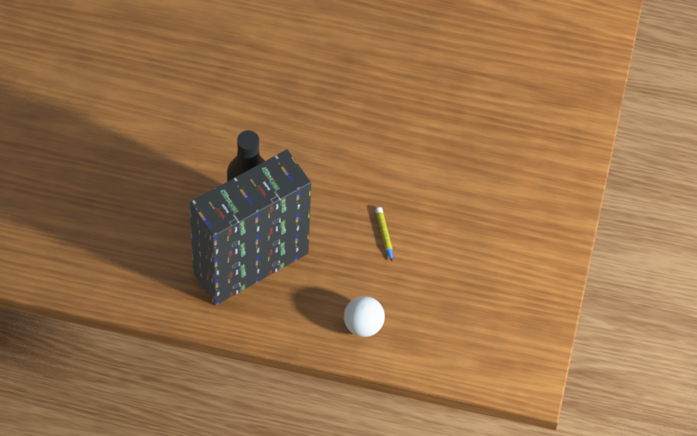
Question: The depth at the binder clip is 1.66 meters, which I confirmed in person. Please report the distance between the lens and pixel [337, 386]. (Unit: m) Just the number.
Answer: 4.08

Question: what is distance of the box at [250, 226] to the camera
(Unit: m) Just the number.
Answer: 3.28

